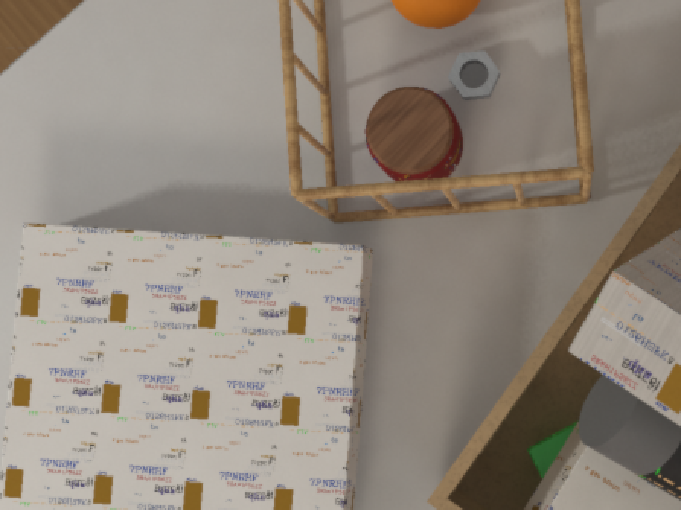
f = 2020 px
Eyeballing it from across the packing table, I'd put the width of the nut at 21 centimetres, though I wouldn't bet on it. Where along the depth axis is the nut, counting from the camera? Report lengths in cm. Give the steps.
True span ≈ 3.1 cm
Opposite edges: (455, 88), (491, 63)
Apparent span = √((491 - 455)² + (88 - 63)²) = 44 px
Distance from the camera = focal length · true span / apparent span = 2020 · 3.1 / 44 = 142.3 cm
